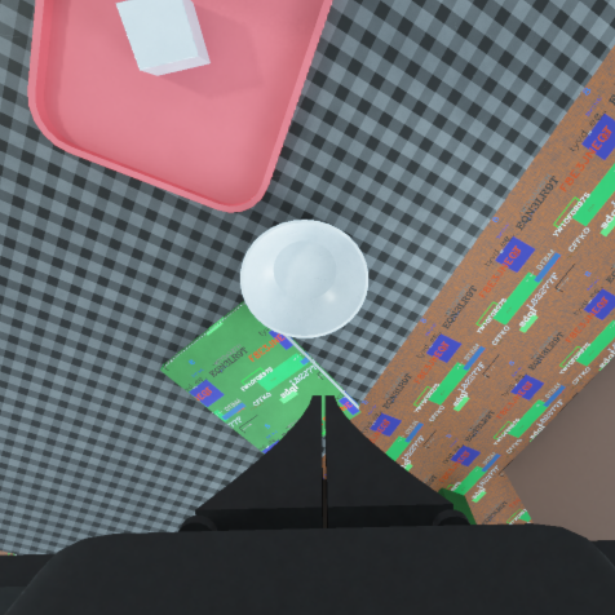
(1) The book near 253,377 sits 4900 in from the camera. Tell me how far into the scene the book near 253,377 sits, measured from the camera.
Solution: I think there's been a mix-up: it looks like 18.6 in, not 4900 in.
